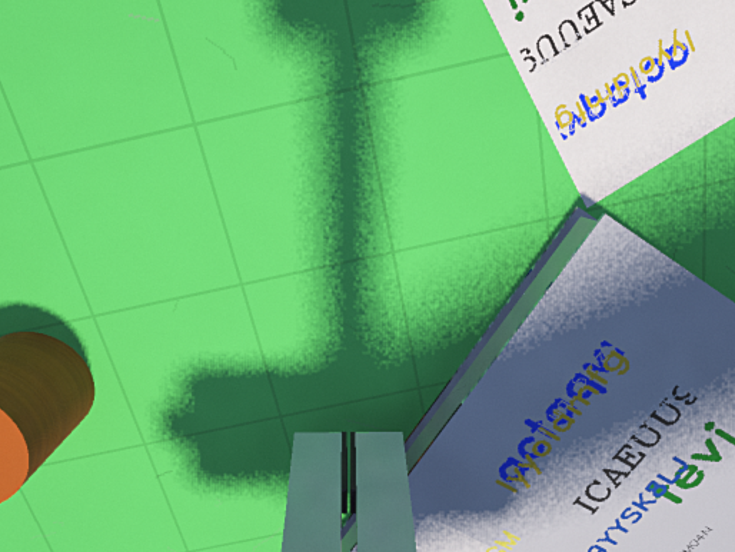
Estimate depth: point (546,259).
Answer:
12.6 cm.
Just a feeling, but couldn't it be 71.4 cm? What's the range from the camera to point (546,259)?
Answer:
It's about 12.6 cm away.
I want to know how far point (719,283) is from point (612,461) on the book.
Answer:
Close to 5.6 cm.
